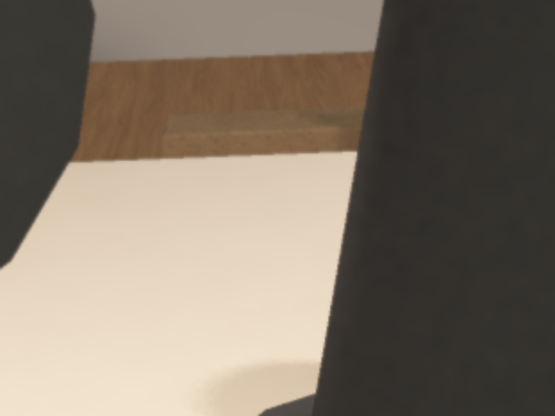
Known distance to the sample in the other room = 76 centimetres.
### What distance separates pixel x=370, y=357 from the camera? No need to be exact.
In camera coordinates, pixel x=370, y=357 has a depth of 26 centimetres.

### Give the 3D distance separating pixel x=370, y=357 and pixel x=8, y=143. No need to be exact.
Pixel x=370, y=357 and pixel x=8, y=143 are 9 centimetres apart.

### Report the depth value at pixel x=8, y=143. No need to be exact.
Seen from the camera, pixel x=8, y=143 lies at a depth of 20 centimetres.

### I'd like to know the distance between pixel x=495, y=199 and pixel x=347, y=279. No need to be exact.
A straight line from pixel x=495, y=199 to pixel x=347, y=279 would be 4 centimetres long.

